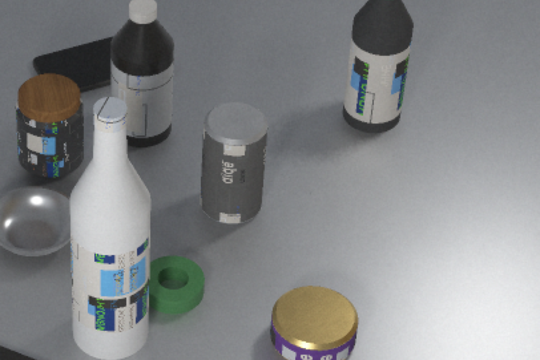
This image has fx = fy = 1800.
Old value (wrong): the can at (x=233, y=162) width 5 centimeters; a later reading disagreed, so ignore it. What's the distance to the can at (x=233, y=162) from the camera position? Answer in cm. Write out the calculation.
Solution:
Physical size ≈ 6.3 cm
Edges: (202, 161), (263, 165)
Apparent size = √((263 − 202)² + (165 − 161)²) = 61 px
Distance from the camera = focal length × physical size / apparent size = 1800 × 6.3 / 61 = 185.9 cm
